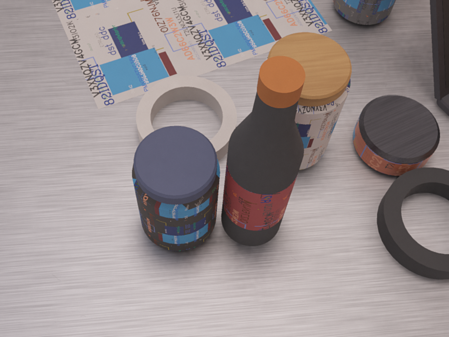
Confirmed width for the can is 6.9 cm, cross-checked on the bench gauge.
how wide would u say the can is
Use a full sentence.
The span of the can from edge to edge is 6.9 cm.

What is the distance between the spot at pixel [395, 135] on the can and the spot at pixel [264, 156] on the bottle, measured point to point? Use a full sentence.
In the real scene, the spot at pixel [395, 135] on the can and the spot at pixel [264, 156] on the bottle are separated by 18.7 cm, point to point.

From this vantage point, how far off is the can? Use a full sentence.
The camera sees the can at a depth of 49.2 cm.

